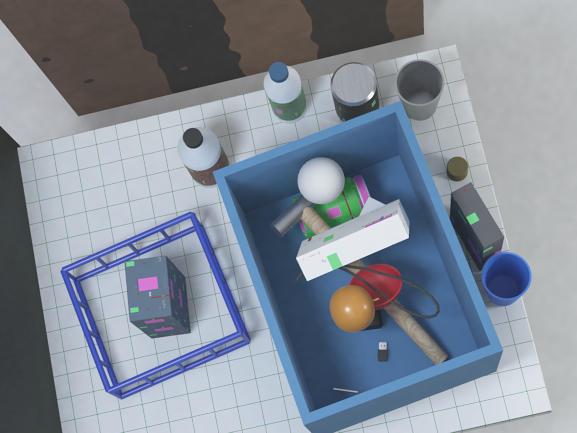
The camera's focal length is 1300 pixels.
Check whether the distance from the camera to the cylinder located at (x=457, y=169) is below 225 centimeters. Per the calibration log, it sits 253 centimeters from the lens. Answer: No
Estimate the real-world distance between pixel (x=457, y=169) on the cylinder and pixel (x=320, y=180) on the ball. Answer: About 33 centimeters
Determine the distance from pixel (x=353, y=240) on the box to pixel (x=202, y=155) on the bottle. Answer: About 38 centimeters
